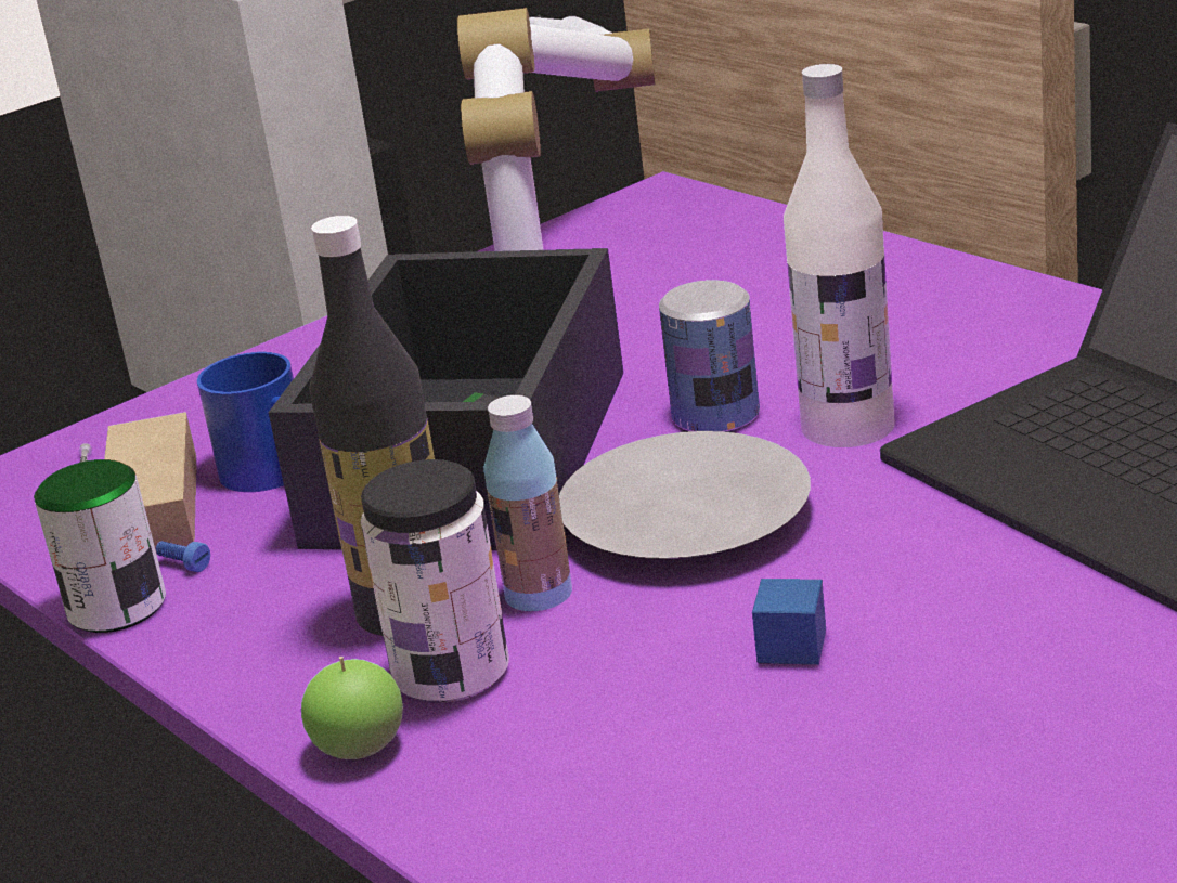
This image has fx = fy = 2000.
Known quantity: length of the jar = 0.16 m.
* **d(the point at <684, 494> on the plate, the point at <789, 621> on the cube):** 0.25 m
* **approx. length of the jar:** 0.16 m
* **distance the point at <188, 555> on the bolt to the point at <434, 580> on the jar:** 0.31 m
